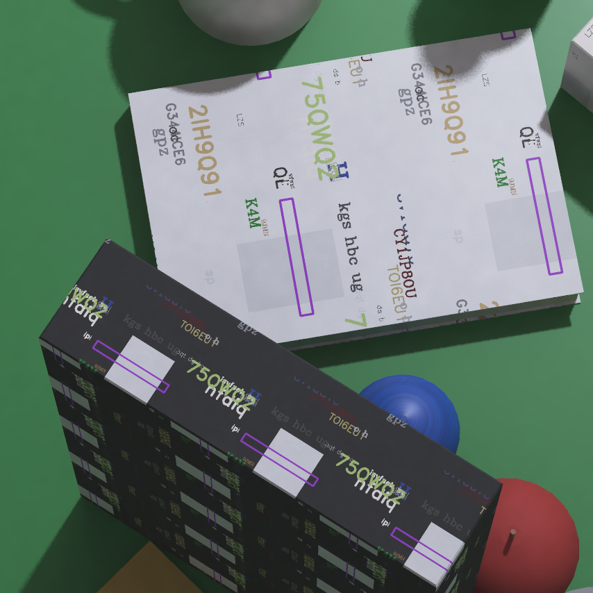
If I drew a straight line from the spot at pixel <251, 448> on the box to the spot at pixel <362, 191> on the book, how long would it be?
approximately 35 cm
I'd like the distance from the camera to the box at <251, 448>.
approximately 143 cm
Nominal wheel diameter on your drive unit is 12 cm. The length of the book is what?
approximately 21 cm
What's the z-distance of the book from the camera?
approximately 176 cm
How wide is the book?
approximately 14 cm
